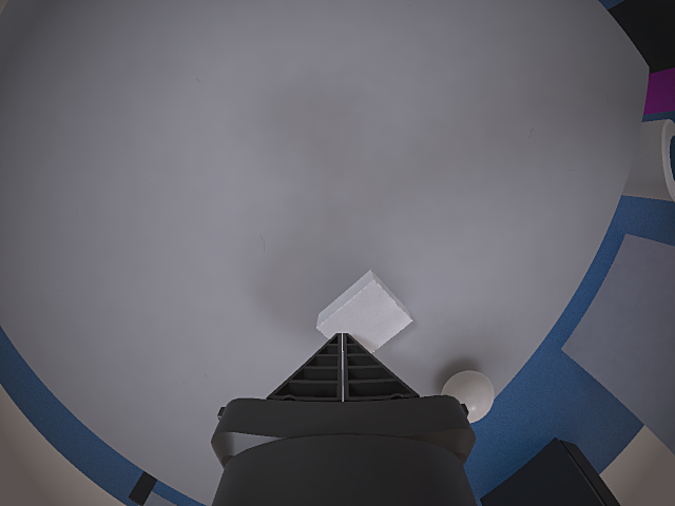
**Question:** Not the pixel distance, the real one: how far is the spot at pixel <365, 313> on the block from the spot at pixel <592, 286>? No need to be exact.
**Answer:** 156 cm

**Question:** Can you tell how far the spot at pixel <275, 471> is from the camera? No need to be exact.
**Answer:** 4 cm

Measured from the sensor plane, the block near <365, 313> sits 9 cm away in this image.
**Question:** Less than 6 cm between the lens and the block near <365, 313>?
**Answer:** No

